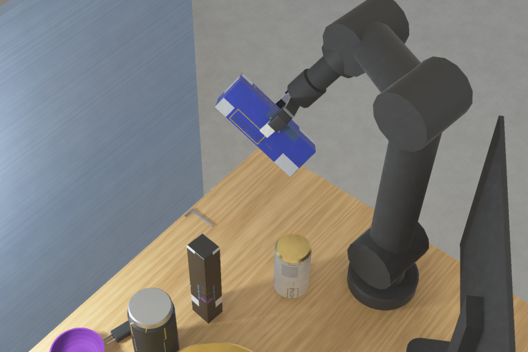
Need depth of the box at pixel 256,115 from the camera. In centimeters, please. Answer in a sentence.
The distance from the camera to the box at pixel 256,115 is 161 cm.

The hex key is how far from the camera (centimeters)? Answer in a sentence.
The z-distance from the camera to the hex key is 177 cm.

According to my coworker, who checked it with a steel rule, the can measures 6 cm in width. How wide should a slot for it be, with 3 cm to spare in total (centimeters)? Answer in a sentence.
Going by the figure you gave, it's 9 cm.

